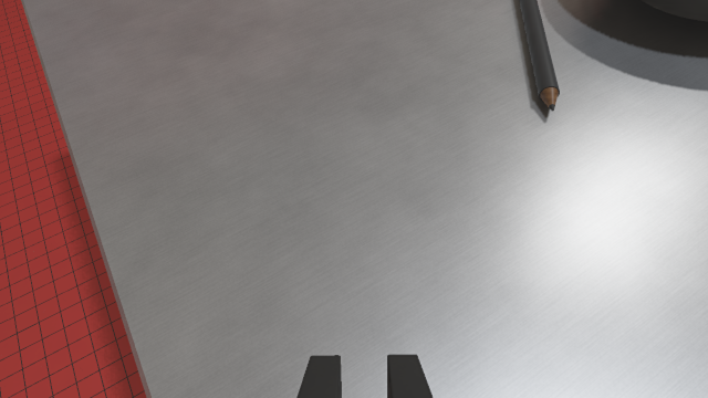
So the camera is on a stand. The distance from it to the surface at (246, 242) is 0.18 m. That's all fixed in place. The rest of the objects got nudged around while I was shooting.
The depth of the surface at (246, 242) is 0.18 m.
